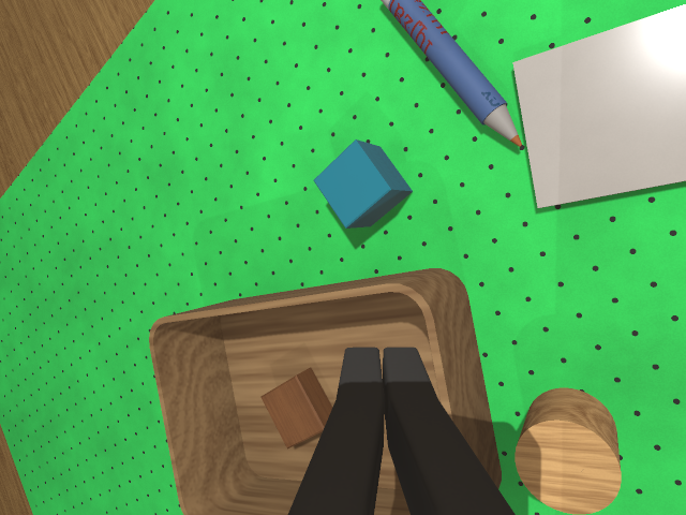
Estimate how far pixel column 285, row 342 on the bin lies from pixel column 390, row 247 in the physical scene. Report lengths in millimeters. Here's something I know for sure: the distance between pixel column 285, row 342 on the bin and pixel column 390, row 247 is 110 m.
Roughly 110 millimetres. The 110 m figure must have the wrong number or unit.
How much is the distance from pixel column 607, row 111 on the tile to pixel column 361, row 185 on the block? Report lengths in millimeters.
That's roughly 129 millimetres.
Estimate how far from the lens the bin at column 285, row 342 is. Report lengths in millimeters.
Depth: 342 millimetres.
